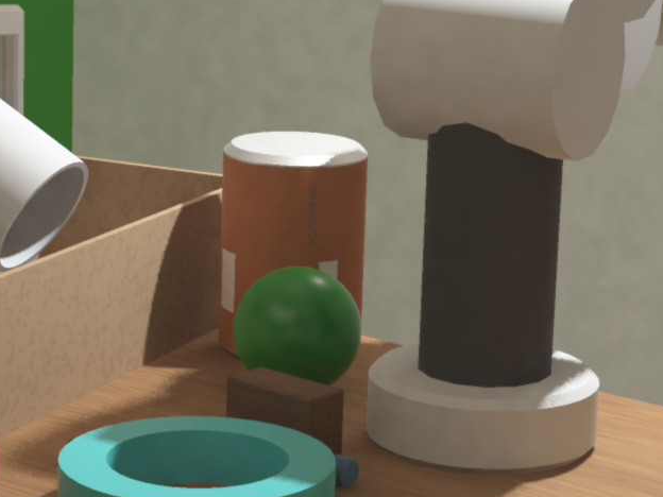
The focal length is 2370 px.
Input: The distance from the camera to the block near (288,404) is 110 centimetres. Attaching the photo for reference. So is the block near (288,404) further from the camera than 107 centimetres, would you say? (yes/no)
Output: Yes.
